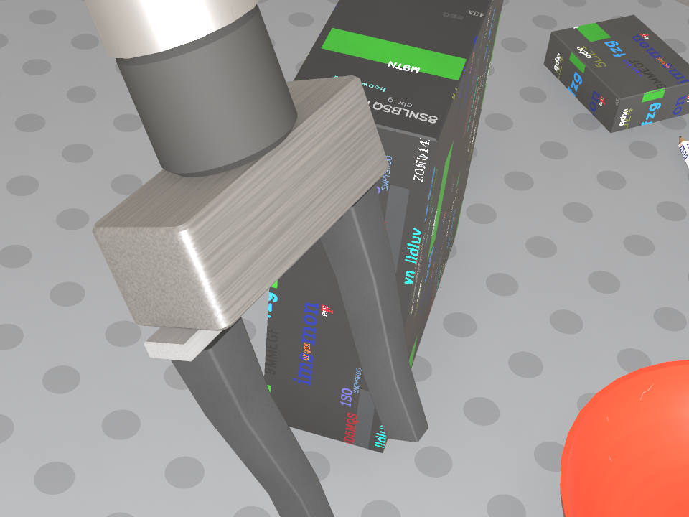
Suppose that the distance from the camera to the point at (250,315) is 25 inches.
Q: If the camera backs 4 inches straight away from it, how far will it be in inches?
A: 29 inches
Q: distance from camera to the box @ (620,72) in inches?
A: 31 inches
